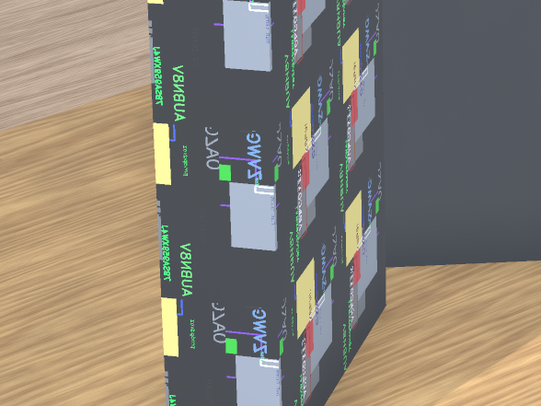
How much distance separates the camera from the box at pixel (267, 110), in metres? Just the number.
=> 1.23
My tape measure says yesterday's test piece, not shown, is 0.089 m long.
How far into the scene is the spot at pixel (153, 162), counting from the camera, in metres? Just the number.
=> 1.67
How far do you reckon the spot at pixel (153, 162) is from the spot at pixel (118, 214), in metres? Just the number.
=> 0.08
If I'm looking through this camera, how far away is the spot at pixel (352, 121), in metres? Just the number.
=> 1.37
